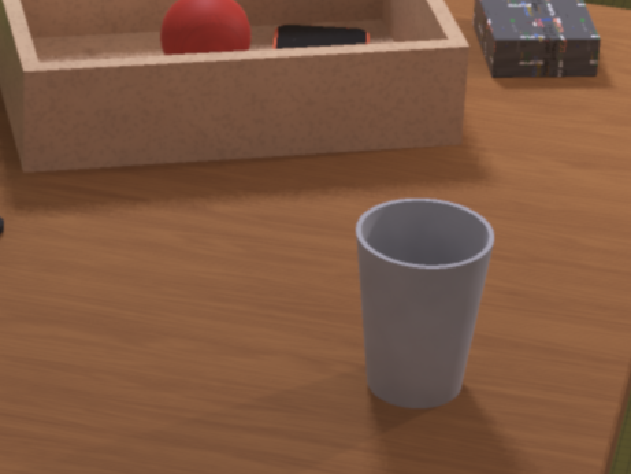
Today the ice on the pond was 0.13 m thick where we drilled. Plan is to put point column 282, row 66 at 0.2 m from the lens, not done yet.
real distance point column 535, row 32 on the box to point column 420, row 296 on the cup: 0.47 m.
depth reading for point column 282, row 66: 2.07 m.
